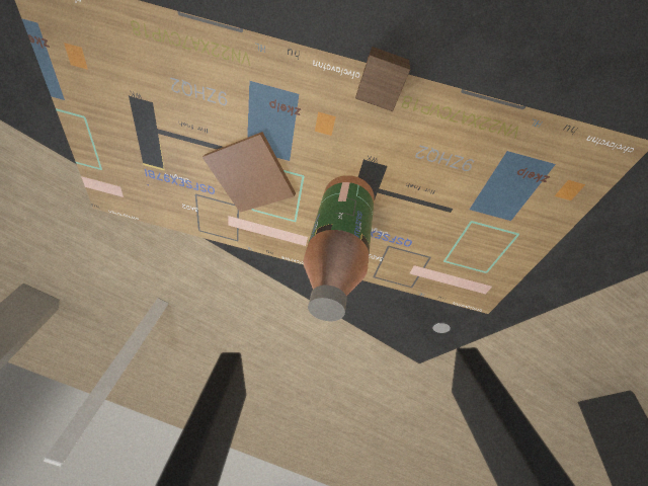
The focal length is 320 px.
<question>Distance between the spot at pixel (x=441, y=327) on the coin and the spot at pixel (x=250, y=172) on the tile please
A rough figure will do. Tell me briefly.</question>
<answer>roughly 37 cm</answer>
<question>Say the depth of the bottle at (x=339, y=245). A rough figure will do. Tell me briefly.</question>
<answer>Roughly 27 cm.</answer>
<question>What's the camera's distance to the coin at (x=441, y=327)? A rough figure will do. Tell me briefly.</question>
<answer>50 cm or so.</answer>
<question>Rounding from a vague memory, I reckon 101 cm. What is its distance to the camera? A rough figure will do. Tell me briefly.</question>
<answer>About 50 cm from the camera.</answer>
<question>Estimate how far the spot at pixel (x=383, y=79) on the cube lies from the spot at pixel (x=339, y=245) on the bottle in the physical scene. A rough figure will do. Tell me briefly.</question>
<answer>Approximately 14 cm.</answer>
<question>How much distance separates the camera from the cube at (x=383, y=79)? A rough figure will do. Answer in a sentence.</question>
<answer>The depth is 25 cm.</answer>
